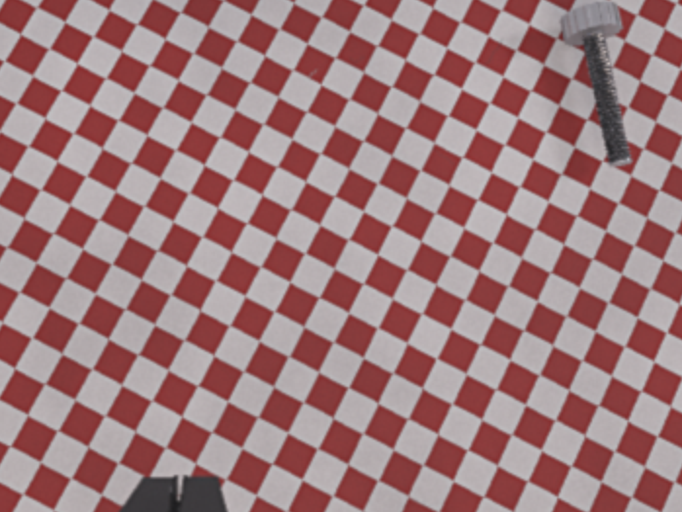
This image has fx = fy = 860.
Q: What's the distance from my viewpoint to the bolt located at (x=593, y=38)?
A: 22.2 cm.
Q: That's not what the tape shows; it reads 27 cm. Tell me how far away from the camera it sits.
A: 27 cm.
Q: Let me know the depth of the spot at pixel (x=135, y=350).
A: 25.3 cm.
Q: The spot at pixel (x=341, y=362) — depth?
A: 25.9 cm.
